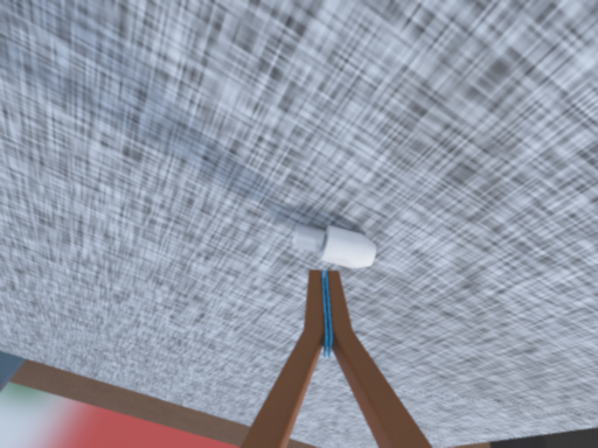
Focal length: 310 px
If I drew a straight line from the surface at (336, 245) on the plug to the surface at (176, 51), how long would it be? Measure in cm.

Around 8.9 cm.

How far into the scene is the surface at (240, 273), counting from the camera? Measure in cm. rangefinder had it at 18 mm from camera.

About 17.6 cm, going by the photo. Is 18 mm a typo?

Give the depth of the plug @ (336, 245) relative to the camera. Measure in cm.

Maybe 12.9 cm.

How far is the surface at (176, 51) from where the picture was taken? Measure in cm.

Close to 9.7 cm.

